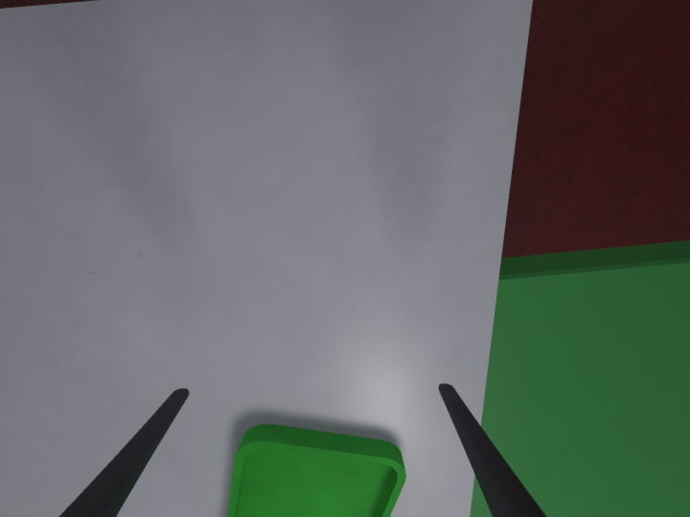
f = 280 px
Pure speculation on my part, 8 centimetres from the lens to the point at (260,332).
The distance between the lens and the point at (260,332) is 17 centimetres.
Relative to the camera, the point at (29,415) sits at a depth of 19 centimetres.
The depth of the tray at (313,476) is 21 centimetres.
